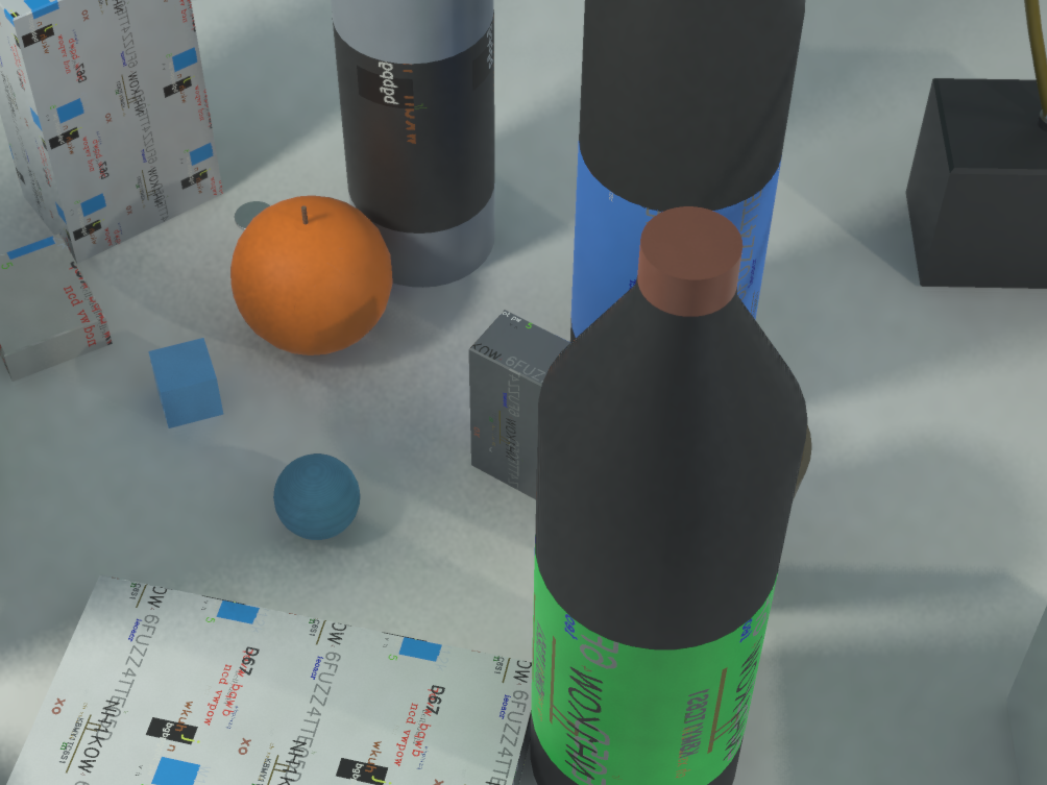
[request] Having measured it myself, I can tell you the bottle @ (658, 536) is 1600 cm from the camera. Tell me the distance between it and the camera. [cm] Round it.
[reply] Roughly 58 cm. The 1600 cm figure must have the wrong number or unit.
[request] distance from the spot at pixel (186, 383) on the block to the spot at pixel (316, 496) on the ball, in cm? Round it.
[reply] 10 cm
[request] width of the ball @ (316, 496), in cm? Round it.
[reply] 4 cm
